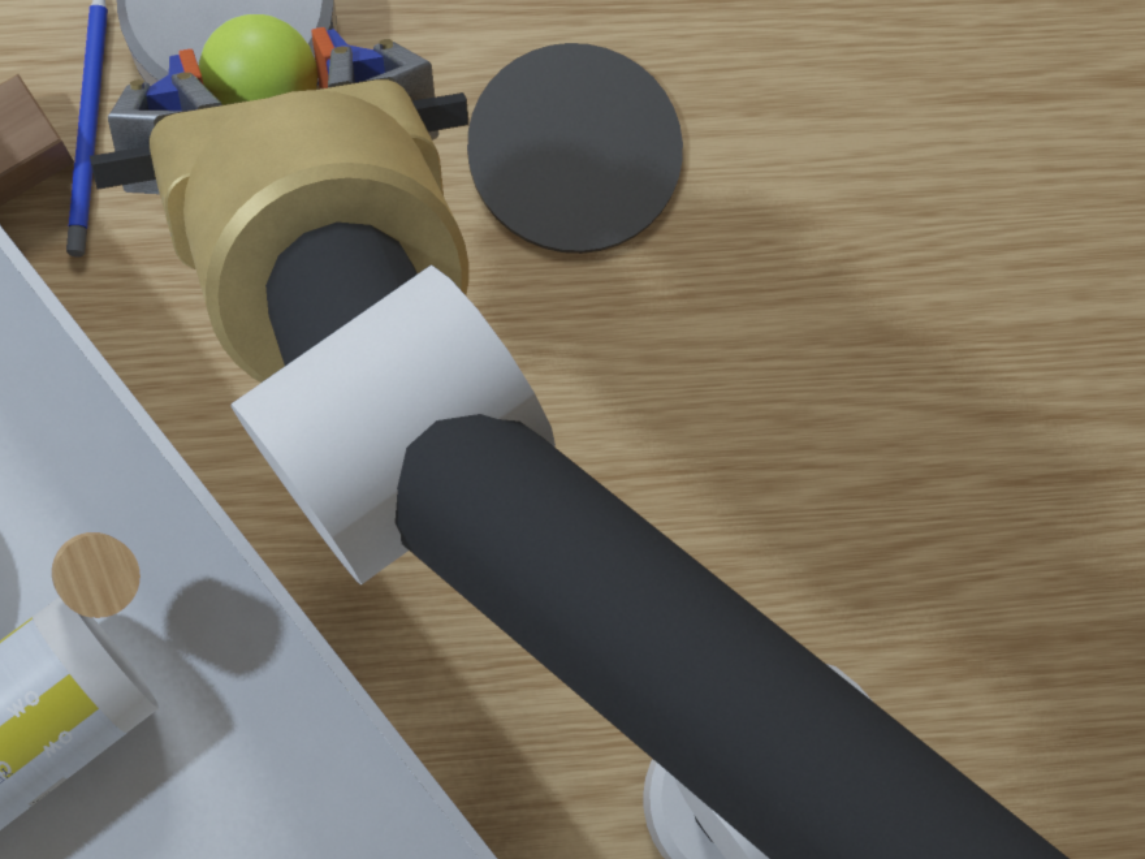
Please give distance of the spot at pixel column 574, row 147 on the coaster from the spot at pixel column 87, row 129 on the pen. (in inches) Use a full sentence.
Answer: From the spot at pixel column 574, row 147 on the coaster to the spot at pixel column 87, row 129 on the pen it is 7.7 inches.
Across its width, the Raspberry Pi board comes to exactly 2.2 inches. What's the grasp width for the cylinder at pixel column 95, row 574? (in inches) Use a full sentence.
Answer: Measured across, the cylinder at pixel column 95, row 574 comes to 1.2 inches.
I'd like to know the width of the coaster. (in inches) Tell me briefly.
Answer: In reality, the coaster is 3.5 inches wide.
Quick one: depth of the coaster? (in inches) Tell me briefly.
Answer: Measured from the camera, the coaster is 30.9 inches away.
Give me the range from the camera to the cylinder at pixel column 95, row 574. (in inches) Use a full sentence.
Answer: Relative to the camera, the cylinder at pixel column 95, row 574 sits at a depth of 26.8 inches.
